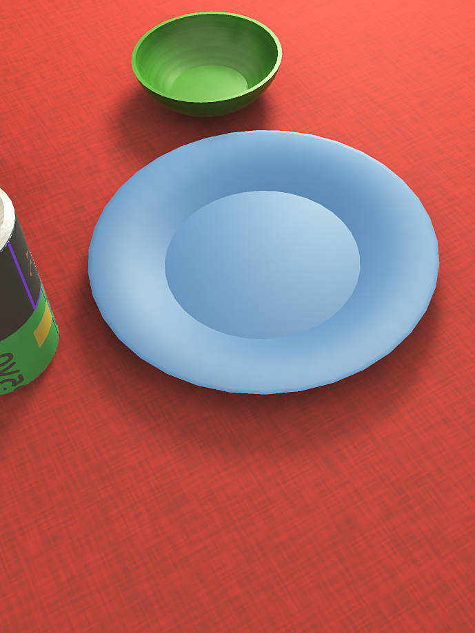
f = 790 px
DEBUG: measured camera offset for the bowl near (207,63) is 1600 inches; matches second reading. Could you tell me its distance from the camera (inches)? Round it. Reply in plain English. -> 1600 inches can't be right. It looks like about 25 inches.
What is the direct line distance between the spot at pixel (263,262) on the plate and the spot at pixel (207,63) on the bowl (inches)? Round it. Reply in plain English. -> Roughly 8 inches.
